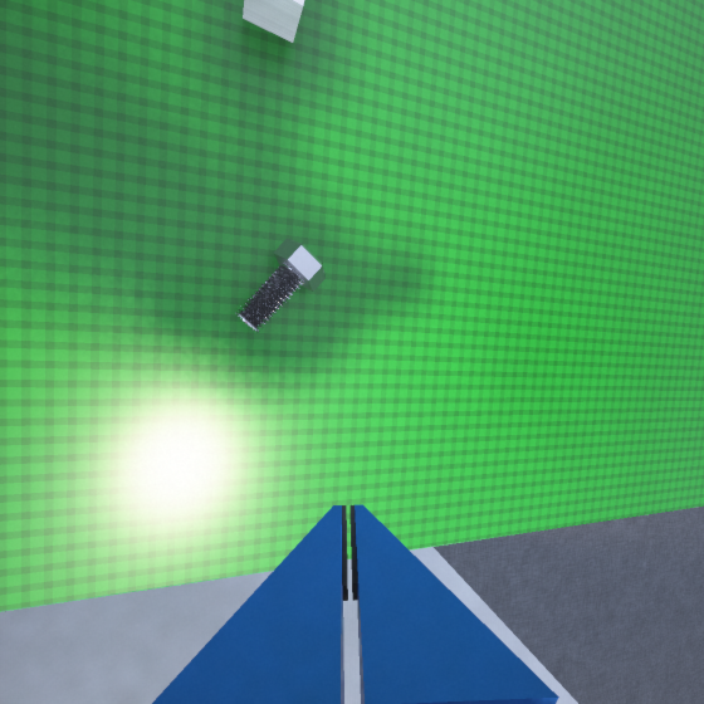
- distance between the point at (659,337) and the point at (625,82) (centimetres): 19.7
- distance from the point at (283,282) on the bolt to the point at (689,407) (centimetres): 37.2
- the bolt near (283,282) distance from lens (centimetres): 19.8
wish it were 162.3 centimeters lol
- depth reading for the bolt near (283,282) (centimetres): 19.8
